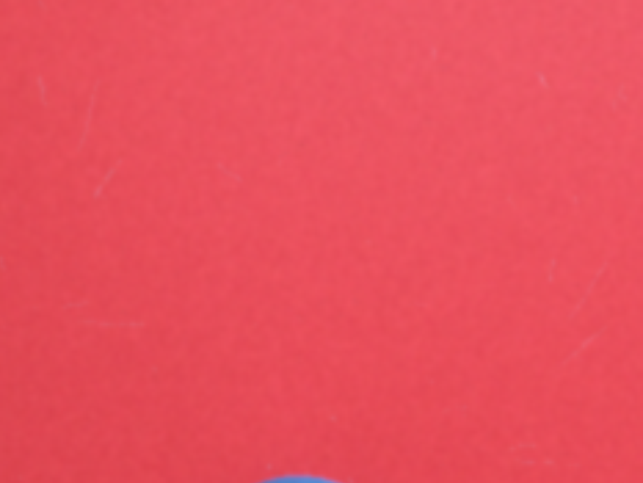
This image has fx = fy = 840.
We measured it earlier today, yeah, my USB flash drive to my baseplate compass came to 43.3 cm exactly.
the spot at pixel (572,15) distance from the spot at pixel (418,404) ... 19.8 cm
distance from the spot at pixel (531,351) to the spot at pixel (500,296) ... 3.5 cm
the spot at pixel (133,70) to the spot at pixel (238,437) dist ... 19.3 cm
